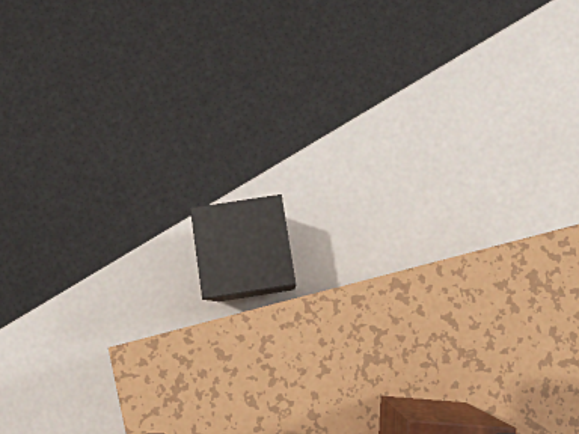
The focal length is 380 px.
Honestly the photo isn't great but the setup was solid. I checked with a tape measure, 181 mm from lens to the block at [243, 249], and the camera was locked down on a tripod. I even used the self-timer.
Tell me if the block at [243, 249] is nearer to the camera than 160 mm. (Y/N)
N
